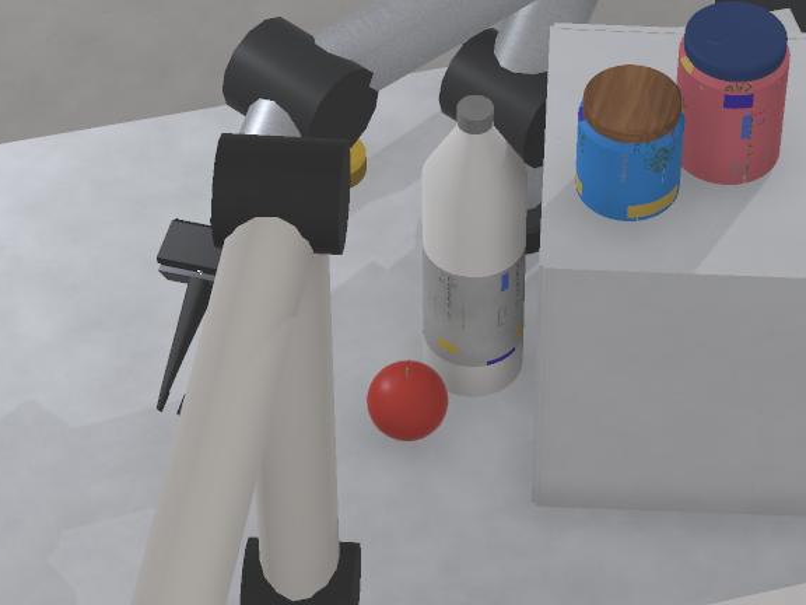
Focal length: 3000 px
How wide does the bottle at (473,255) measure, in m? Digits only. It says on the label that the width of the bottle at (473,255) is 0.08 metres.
0.08
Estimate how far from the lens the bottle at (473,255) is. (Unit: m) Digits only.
2.34
